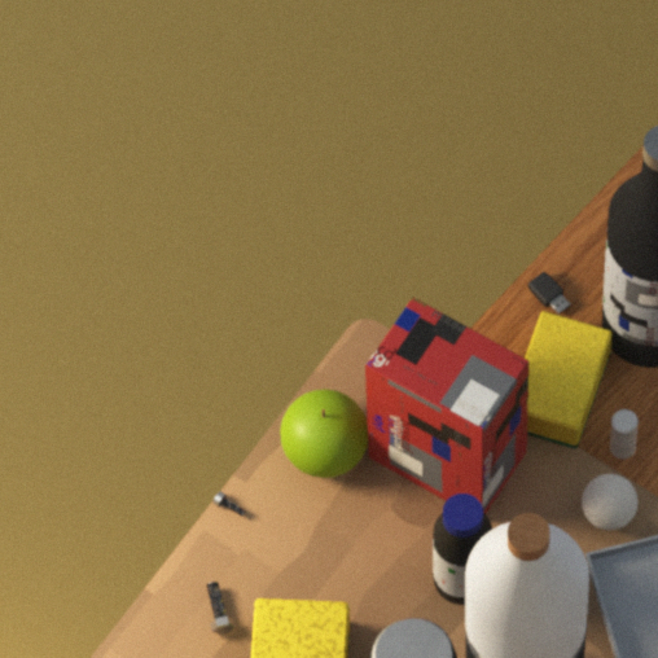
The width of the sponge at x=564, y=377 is 0.05 m.
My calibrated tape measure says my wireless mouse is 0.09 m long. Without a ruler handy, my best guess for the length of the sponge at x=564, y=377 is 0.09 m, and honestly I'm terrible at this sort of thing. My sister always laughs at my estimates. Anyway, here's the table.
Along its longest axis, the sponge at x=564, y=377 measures 0.1 m.
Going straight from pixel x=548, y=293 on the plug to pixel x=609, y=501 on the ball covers 0.2 m.
